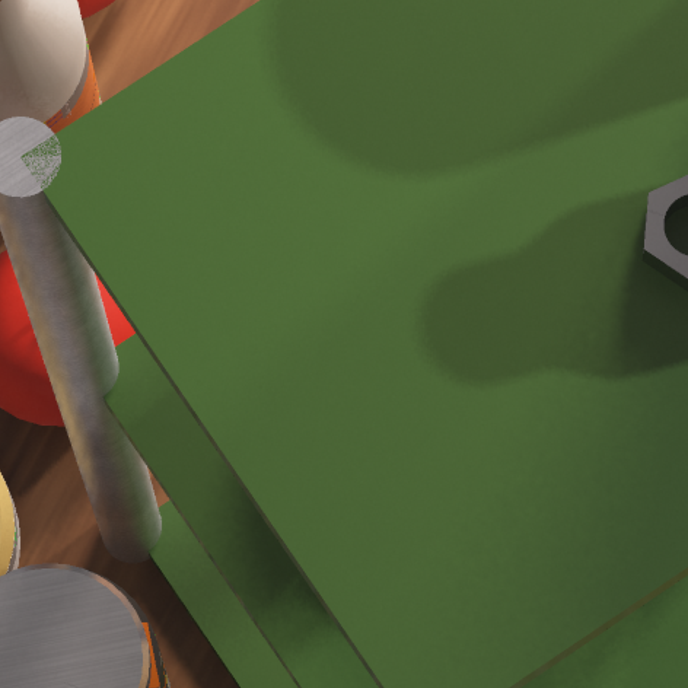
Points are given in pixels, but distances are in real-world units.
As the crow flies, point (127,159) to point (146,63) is 0.55 m.
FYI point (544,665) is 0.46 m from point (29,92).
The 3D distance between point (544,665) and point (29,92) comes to 0.46 m.
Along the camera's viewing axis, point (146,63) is 1.96 m out.
